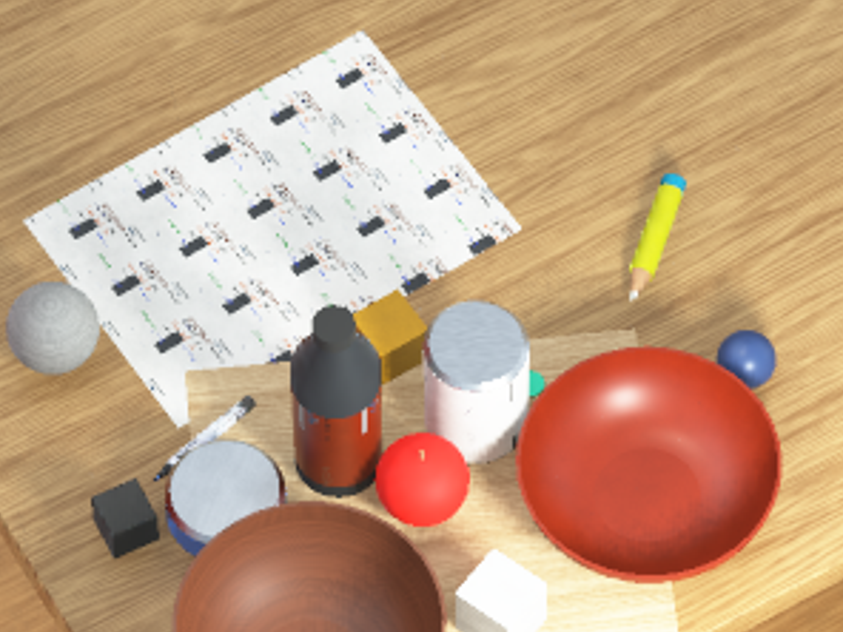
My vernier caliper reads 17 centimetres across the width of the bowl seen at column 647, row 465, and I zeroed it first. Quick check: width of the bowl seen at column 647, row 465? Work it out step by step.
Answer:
True size = 17.0 cm (given)
Answer: 17.0 cm
